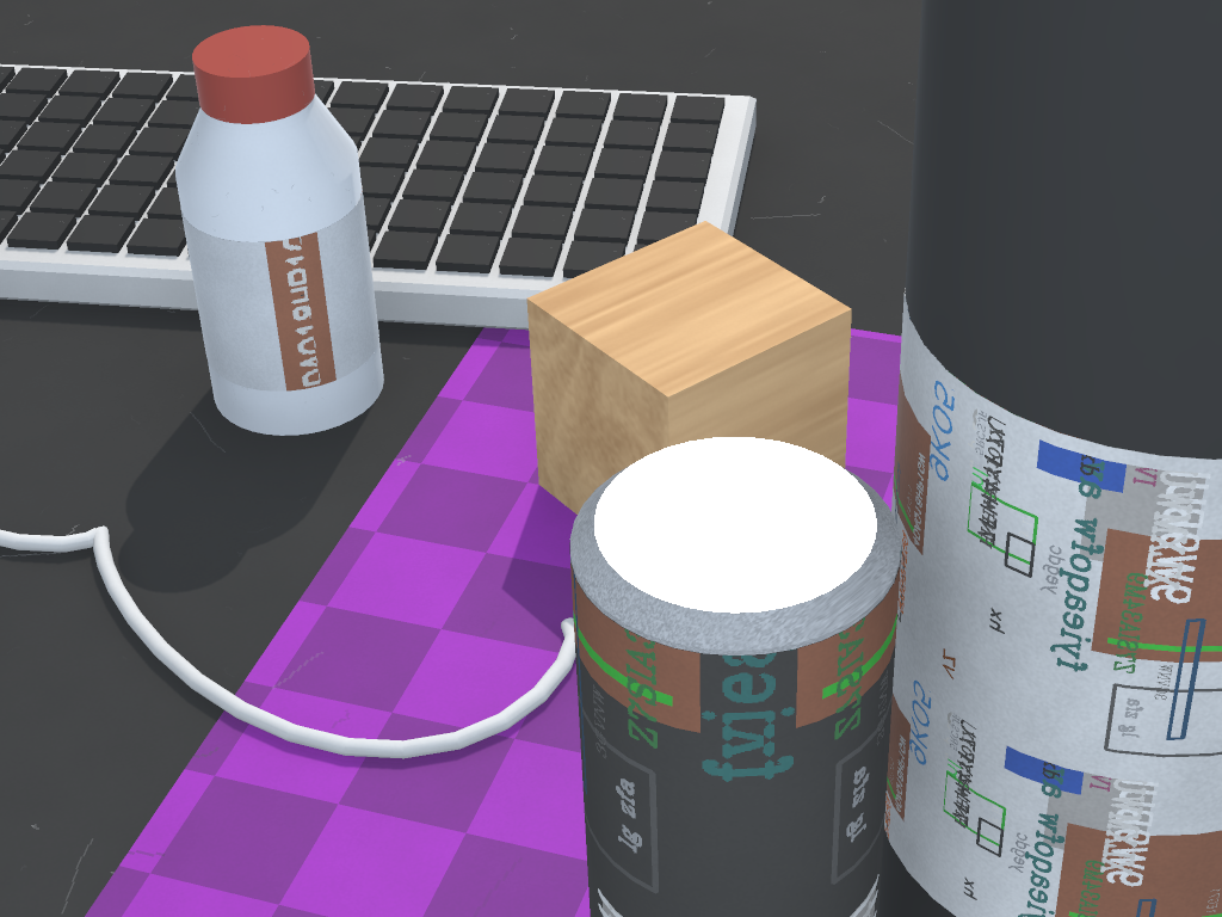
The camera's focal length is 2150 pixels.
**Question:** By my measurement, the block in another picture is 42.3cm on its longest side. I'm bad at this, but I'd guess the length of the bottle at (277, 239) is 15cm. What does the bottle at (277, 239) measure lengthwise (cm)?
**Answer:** It's about 11.1cm long.

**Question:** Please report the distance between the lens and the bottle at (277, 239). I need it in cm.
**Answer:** Around 55.8cm.

